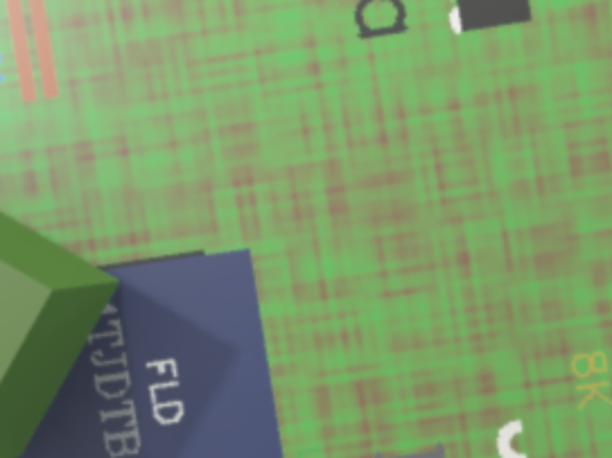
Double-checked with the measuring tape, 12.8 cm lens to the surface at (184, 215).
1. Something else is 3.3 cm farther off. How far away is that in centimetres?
16.1 cm
